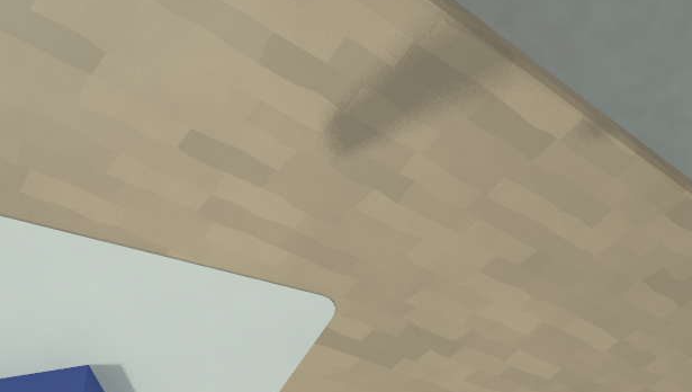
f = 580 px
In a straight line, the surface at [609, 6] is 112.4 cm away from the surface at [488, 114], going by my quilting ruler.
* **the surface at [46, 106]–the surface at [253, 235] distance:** 9 cm
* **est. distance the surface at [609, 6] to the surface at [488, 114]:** 112.4 cm
